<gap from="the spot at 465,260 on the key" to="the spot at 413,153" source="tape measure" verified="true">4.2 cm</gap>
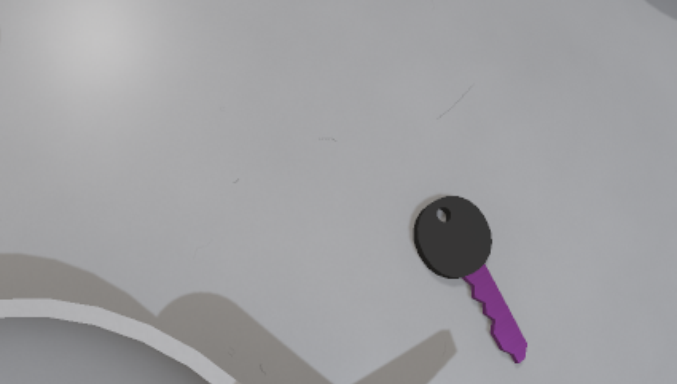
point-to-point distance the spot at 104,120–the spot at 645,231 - 22.1 cm.
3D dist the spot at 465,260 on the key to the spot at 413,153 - 4.2 cm.
